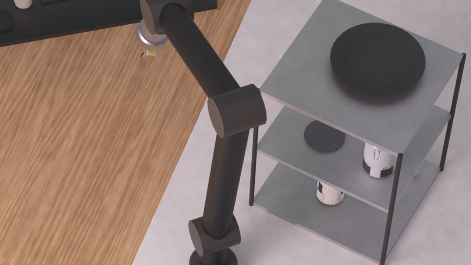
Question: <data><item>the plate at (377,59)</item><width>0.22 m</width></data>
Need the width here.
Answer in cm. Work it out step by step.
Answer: True size: about 22.0 cm (your figure)
There's nothing to calculate: the width is 22.0 cm.
